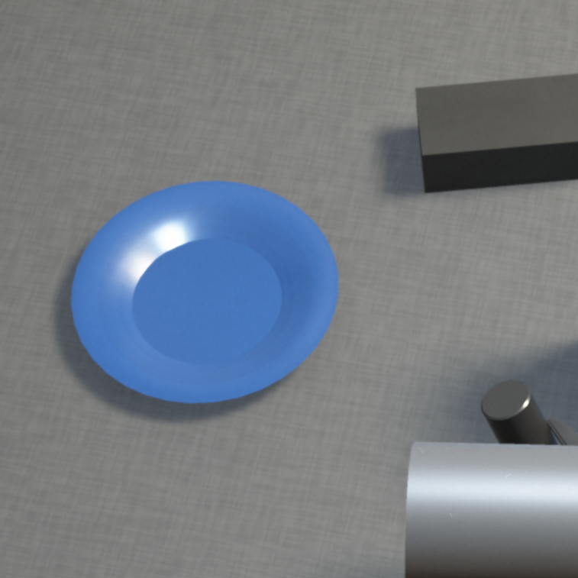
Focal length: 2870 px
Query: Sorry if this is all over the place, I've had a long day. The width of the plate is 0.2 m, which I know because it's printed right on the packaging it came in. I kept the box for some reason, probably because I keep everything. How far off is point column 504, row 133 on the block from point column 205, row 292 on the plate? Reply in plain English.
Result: 0.26 m
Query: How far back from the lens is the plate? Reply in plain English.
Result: Depth: 2.17 m.
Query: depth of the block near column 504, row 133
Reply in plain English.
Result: 2.19 m from the camera.
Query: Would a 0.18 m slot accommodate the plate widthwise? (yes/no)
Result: No
